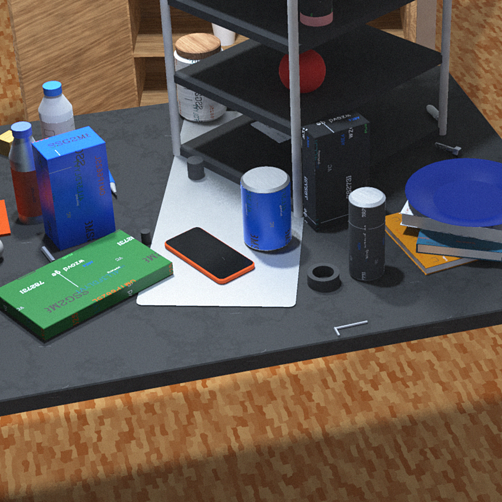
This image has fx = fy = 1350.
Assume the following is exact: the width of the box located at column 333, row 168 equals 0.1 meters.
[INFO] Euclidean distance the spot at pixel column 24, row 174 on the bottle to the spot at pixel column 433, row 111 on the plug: 0.7 meters
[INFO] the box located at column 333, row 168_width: 0.1 meters
